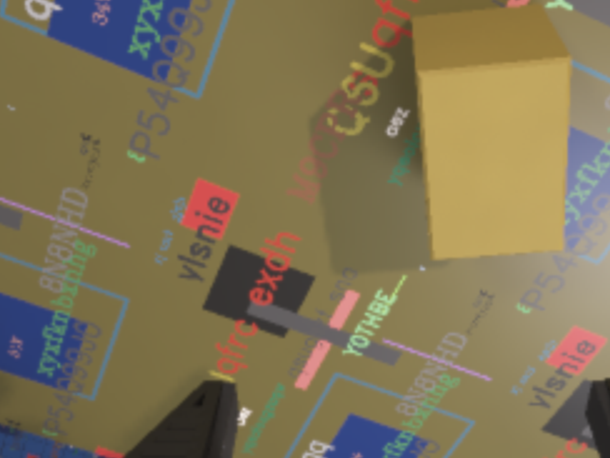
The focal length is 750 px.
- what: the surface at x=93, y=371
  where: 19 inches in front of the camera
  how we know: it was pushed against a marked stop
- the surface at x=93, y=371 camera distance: 19 inches.
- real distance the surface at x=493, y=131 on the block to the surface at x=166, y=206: 8 inches.
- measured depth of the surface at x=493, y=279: 16 inches.
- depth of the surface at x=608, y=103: 14 inches.
